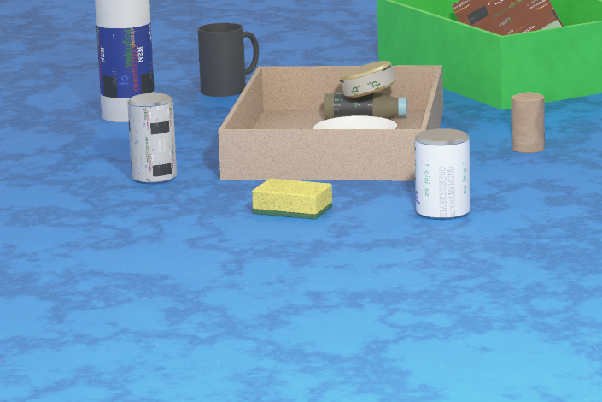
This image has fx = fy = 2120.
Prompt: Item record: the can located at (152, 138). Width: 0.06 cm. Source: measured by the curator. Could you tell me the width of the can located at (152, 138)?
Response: It looks closer to 0.06m, so I'd double-check that 0.06 cm.

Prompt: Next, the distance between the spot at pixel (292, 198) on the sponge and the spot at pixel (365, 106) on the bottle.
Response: 0.49m

